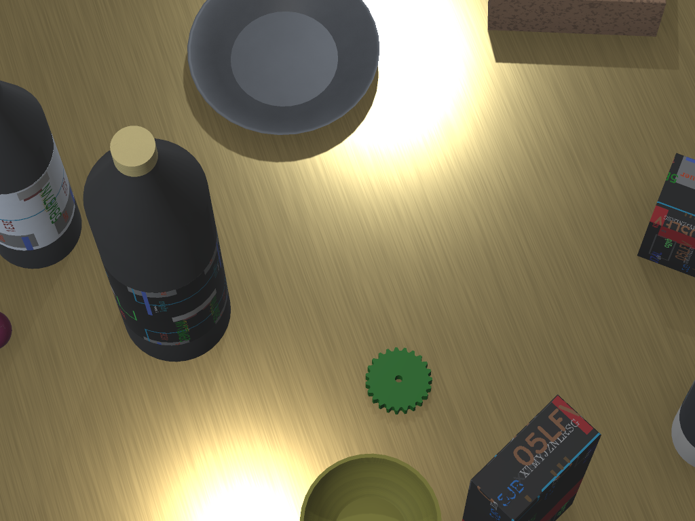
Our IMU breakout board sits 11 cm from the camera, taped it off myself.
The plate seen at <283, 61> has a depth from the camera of 157 cm.
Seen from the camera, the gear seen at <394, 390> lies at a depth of 146 cm.
